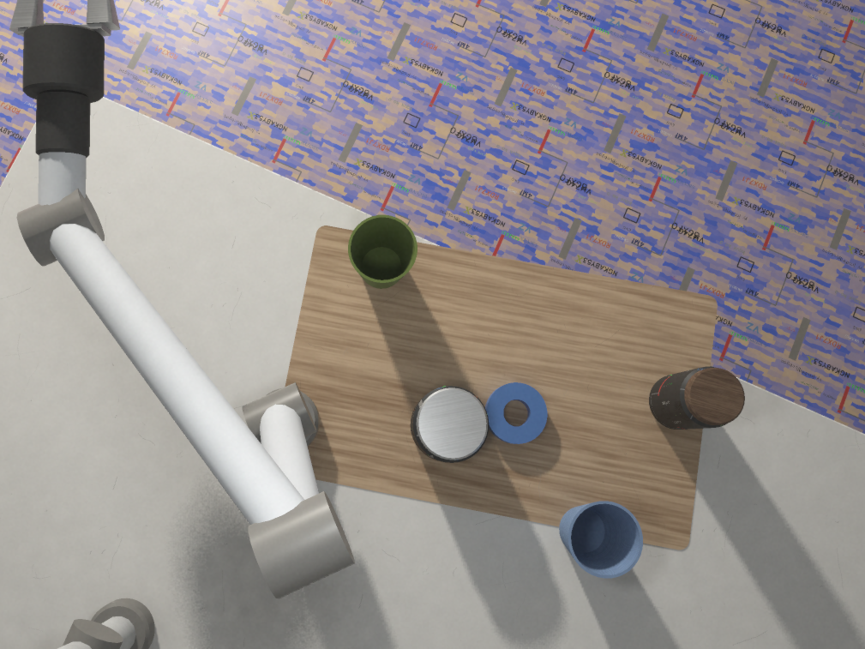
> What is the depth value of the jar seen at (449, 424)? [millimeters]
1043 millimetres
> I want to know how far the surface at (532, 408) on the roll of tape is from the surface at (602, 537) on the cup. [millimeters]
169 millimetres
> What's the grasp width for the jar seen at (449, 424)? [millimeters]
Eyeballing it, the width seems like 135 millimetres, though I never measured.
85 millimetres
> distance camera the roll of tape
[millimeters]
1123 millimetres
